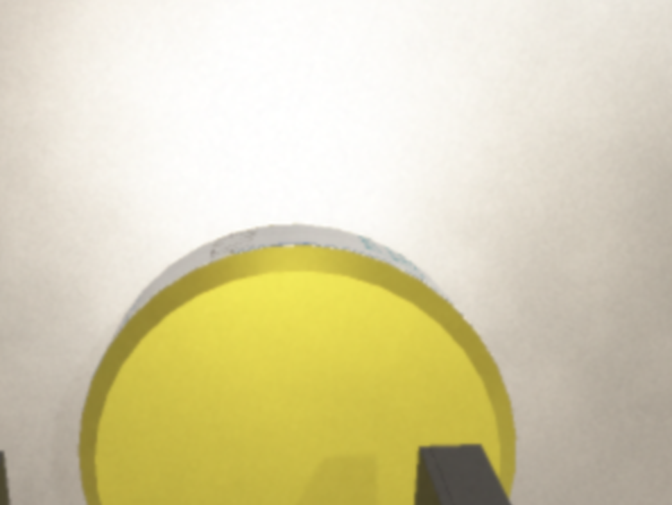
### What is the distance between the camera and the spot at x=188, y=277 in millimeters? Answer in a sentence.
The distance between the lens and the spot at x=188, y=277 is 185mm.

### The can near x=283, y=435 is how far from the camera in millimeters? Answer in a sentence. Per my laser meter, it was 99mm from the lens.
The depth at the can near x=283, y=435 is 99mm.

